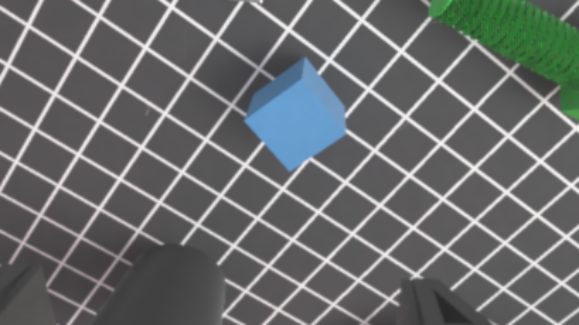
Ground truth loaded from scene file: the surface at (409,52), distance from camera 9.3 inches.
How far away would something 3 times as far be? That would be 27.9 inches.
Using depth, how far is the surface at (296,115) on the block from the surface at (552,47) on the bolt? Straight line: 4.4 inches.
